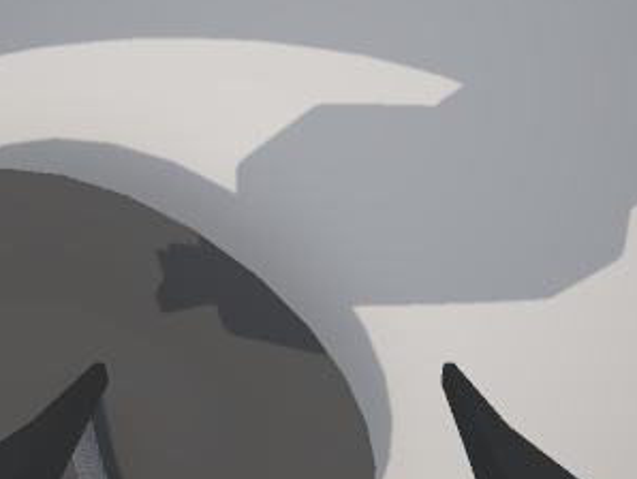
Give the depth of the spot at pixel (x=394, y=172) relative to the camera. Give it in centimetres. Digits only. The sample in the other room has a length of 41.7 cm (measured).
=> 14.5
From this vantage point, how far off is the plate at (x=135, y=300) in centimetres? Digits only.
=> 14.8
